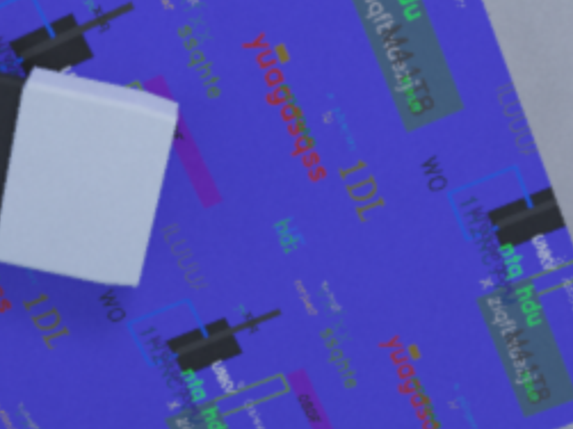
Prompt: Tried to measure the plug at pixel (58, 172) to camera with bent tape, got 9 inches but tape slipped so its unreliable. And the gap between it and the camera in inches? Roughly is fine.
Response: 8 inches

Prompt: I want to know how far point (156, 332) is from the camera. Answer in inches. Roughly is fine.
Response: 9 inches

